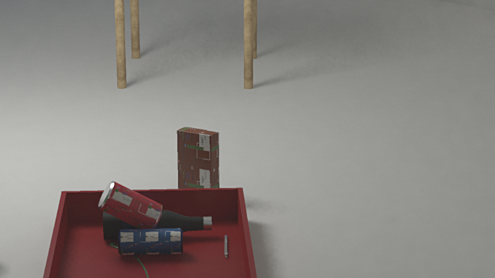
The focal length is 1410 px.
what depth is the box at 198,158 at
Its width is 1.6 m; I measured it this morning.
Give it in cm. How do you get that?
1.6 m can't be right, so I'll go by the picture.
Actual size ≈ 10.0 cm
Edge pixels: (177, 157), (219, 157)
Apparent size = 219 - 177 = 42 px
Distance from the camera = focal length · actual size / apparent size = 1410 · 10.0 / 42 = 335.7 cm
